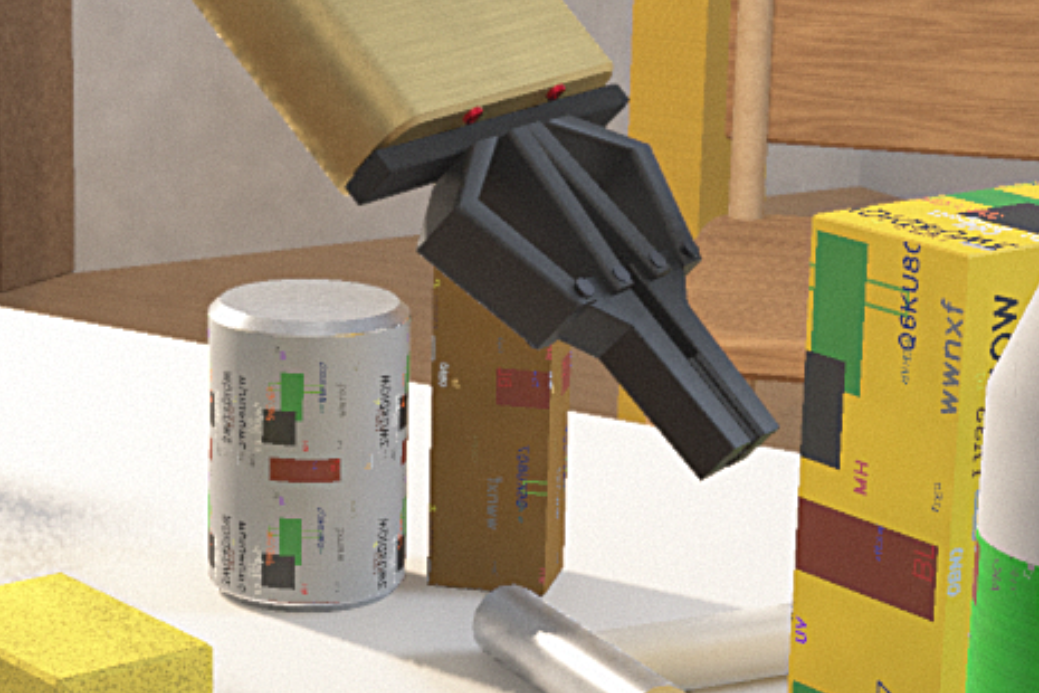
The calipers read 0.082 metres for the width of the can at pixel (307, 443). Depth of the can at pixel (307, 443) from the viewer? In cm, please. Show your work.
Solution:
Actual size = 8.2 cm (as stated)
Edge pixels: (208, 445), (407, 445)
Apparent size = 407 - 208 = 199 px
Focal length ≈ 3230 px
Depth = focal length · actual size / apparent size = 3230 · 8.2 / 199 = 133.1 cm
